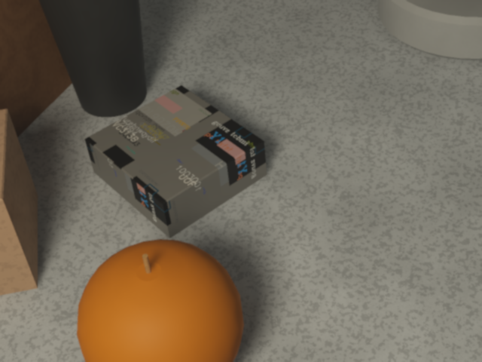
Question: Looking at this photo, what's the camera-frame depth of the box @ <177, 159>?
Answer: 0.482 m

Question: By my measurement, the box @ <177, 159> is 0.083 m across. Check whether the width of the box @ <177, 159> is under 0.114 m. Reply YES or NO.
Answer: YES

